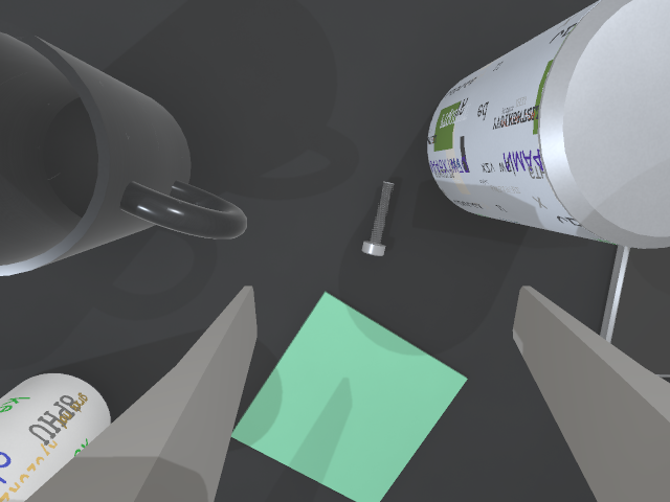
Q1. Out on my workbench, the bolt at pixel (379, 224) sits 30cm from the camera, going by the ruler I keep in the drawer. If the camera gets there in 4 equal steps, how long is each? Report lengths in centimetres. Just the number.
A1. 7.5

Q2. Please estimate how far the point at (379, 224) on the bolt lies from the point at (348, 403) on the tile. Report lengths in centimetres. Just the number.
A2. 13.9

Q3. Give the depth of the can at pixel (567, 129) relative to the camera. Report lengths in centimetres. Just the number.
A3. 15.7

